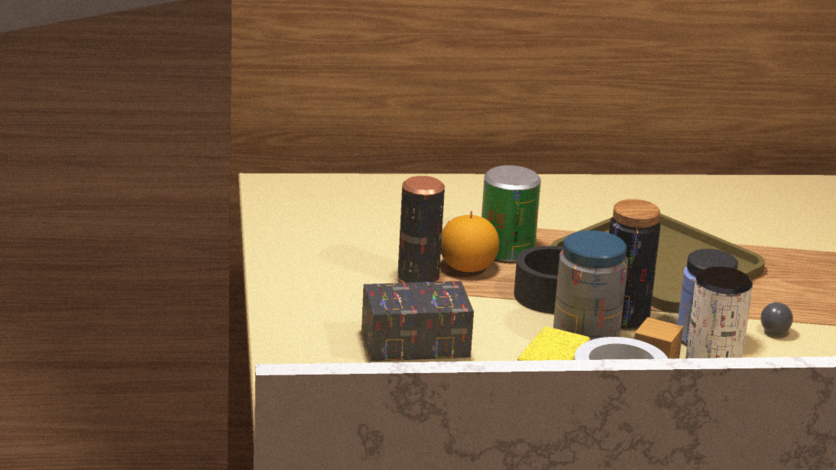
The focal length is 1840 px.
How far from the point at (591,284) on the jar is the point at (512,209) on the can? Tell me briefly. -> Looks like 0.25 m.
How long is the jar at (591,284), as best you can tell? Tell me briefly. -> Approximately 0.13 m.
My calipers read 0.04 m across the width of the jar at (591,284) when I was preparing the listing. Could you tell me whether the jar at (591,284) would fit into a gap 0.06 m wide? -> yes
